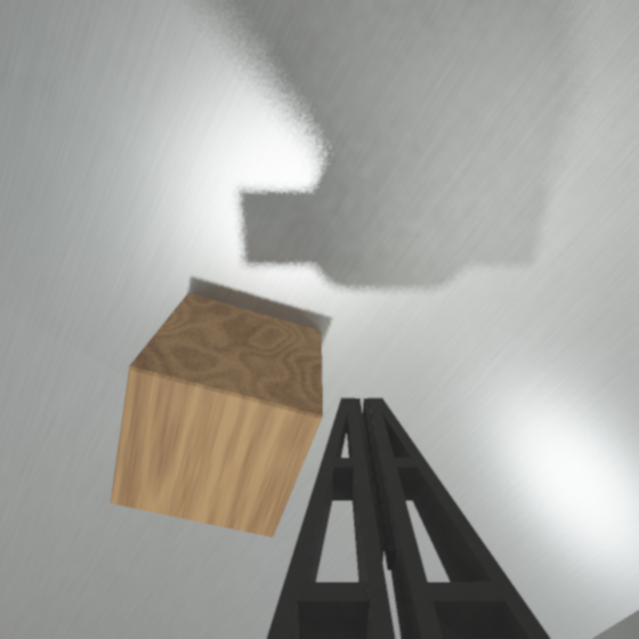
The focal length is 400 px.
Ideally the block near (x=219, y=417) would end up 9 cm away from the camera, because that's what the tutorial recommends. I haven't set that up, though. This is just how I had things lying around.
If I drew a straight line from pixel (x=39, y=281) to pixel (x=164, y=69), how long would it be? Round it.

9 cm

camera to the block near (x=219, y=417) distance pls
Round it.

11 cm

